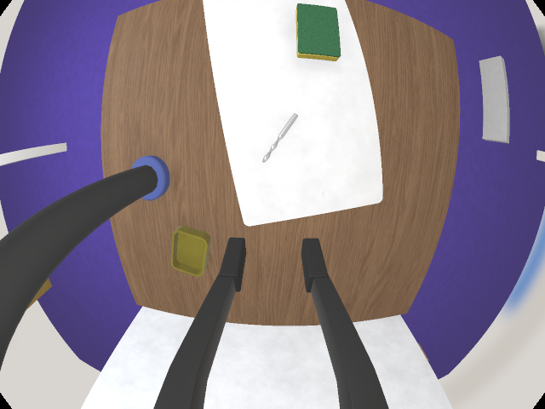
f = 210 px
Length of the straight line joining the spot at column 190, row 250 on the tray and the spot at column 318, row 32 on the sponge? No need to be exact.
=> 50 centimetres.
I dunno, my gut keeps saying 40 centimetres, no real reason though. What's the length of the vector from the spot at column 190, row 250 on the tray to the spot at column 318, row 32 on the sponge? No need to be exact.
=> 50 centimetres.
